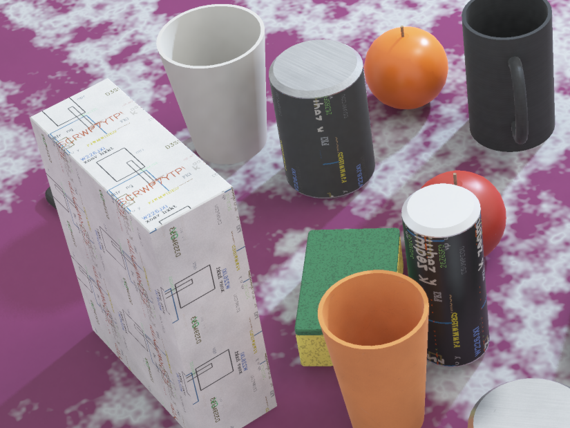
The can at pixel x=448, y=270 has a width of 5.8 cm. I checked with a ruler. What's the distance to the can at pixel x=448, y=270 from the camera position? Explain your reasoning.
Physical size = 5.8 cm, as given
Endpoints: (411, 278), (484, 272)
Size in pixels = √((484 - 411)² + (278 - 272)²) = 73 px
Focal length ≈ 1630 px
Depth = focal length · physical size / size in pixels = 1630 · 5.8 / 73 = 129.5 cm
